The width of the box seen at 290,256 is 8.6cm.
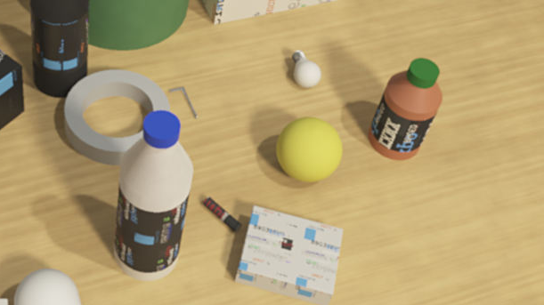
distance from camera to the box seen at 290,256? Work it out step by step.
Actual size = 8.6 cm (from the question)
Endpoints: (244, 244), (337, 268)
Apparent size = sqrt((337 - 244)^2 + (268 - 244)^2) = 96 px
Focal length: about 930 px
Depth = focal length * actual size / apparent size = 930 * 8.6 / 96 = 83.3 cm
